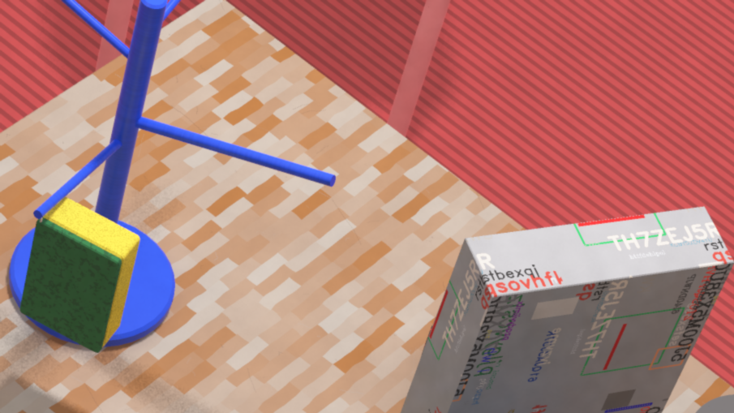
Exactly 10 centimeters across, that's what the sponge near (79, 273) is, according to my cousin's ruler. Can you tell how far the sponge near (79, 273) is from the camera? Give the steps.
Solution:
Actual size ≈ 10.0 cm, as given
Endpoints: (31, 248), (126, 298)
Size in the image = √((126 - 31)² + (298 - 248)²) = 107 px
Focal length ≈ 2720 px
Distance from the camera = focal length · actual size / size in the image = 2720 · 10.0 / 107 = 254.2 cm
